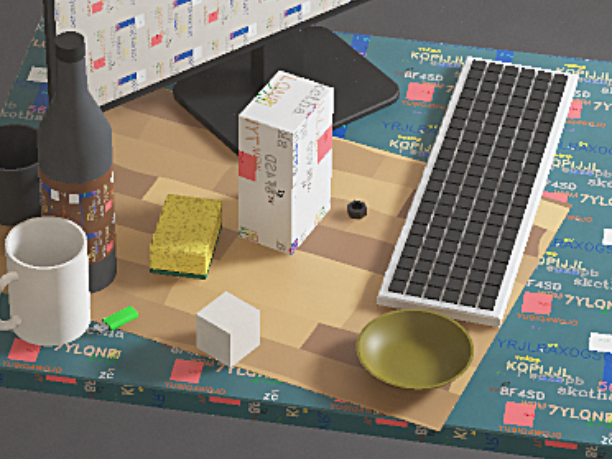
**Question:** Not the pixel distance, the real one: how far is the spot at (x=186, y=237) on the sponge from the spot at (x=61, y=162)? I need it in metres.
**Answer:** 0.19

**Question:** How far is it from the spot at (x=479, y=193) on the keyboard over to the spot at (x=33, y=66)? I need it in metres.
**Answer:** 0.56

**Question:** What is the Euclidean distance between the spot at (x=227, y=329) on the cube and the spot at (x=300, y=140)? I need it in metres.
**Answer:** 0.22

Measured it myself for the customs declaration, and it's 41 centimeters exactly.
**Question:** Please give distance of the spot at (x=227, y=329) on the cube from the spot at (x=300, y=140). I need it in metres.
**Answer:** 0.41

